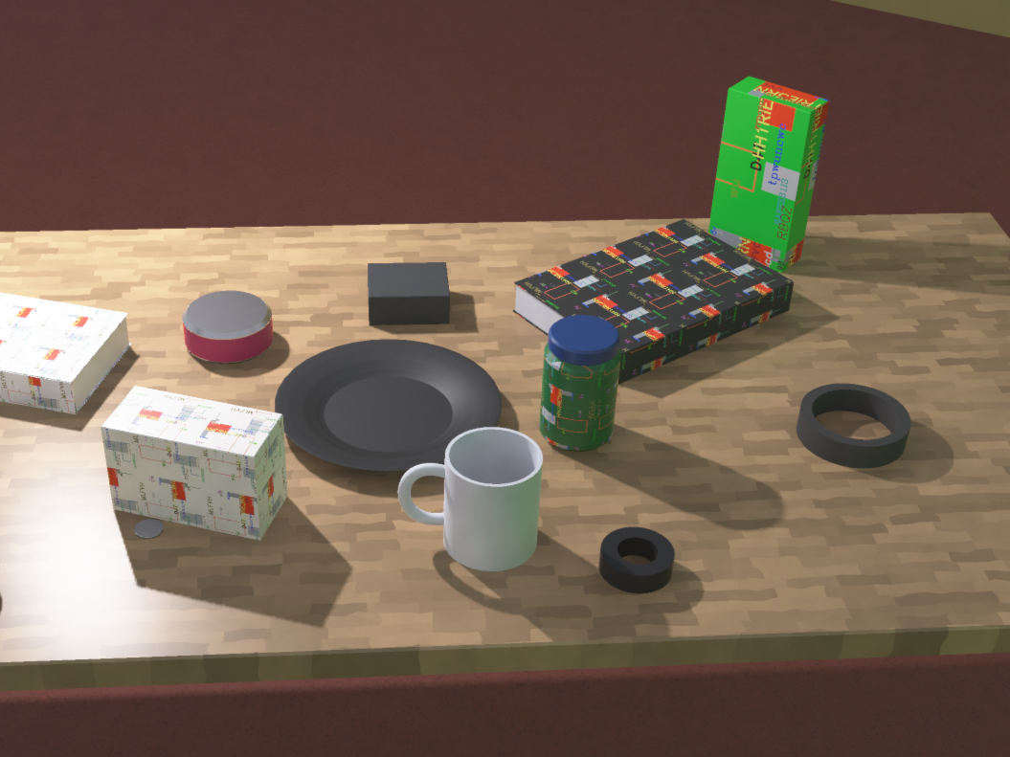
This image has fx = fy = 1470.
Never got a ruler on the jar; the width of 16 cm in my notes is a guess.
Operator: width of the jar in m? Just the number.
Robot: 0.06
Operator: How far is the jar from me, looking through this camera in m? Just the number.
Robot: 1.24
